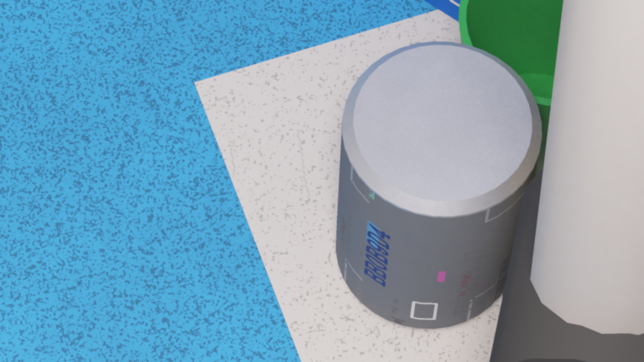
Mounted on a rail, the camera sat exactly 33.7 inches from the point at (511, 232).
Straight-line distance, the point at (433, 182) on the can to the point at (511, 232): 2.1 inches.
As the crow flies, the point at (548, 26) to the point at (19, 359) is 10.1 inches.
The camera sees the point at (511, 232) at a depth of 33.7 inches.
